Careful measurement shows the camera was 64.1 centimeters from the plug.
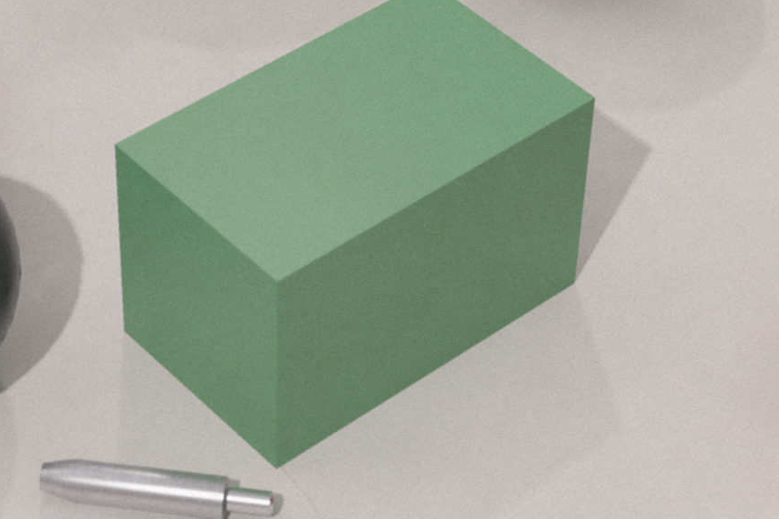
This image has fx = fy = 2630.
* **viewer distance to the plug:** 64.1 centimeters
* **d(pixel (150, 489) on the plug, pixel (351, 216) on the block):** 8.3 centimeters
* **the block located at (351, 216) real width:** 9.1 centimeters
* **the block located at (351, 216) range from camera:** 63.2 centimeters
